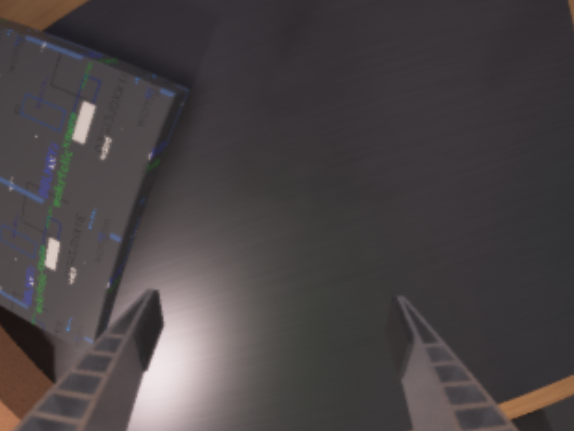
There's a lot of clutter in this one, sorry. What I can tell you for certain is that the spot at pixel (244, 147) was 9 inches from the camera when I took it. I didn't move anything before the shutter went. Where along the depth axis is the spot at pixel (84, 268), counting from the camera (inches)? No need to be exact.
approx. 9 inches

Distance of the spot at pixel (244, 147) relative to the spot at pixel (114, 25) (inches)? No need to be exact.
approx. 4 inches

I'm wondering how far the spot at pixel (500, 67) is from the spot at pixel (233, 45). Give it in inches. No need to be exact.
approx. 6 inches

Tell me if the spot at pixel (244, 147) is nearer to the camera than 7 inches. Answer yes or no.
no

